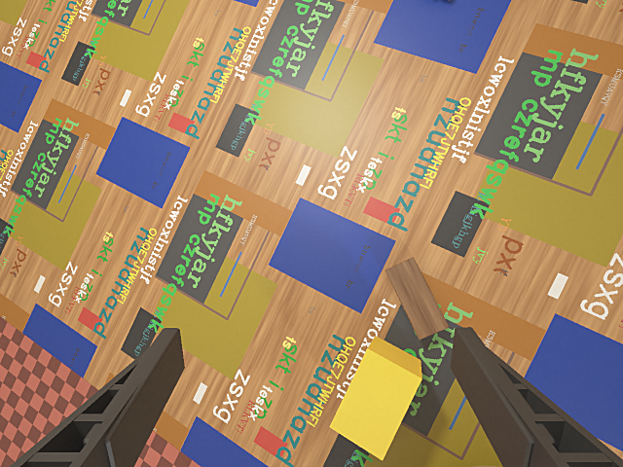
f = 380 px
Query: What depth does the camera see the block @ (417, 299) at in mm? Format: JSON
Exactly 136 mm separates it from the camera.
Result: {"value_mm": 136}
